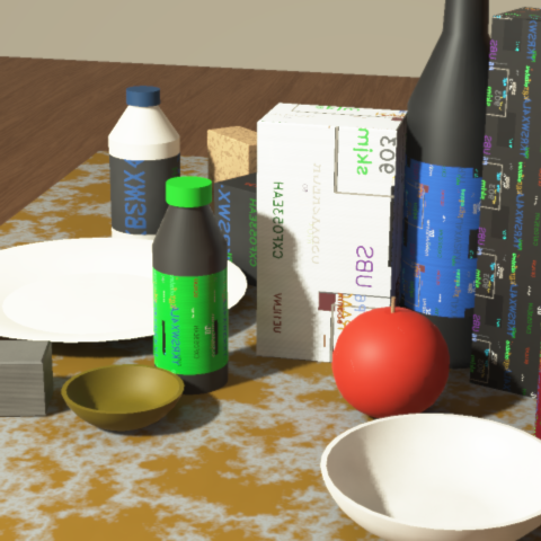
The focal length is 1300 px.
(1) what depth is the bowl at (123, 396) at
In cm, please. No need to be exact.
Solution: 87
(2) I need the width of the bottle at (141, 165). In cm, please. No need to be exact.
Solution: 6
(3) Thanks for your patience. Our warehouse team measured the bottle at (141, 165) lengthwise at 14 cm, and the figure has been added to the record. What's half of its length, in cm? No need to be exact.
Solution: 7
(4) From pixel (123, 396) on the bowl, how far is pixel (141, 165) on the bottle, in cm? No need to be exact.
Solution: 34
